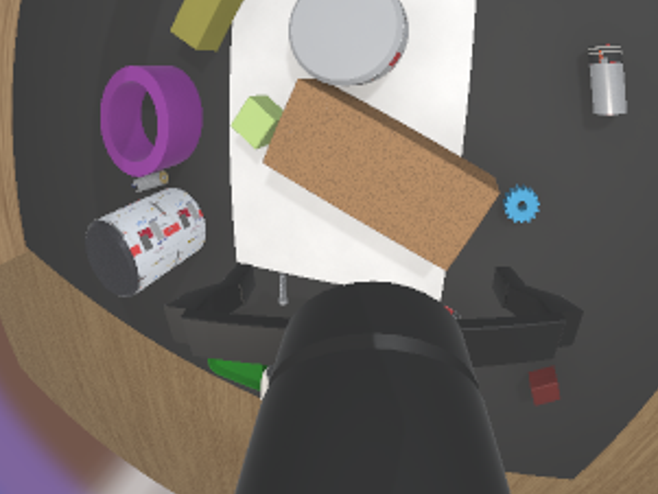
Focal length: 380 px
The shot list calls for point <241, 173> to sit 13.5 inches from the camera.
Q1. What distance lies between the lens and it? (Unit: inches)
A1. 13.3

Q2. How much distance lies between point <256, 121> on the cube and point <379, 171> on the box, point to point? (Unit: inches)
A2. 4.2

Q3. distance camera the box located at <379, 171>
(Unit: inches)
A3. 9.7

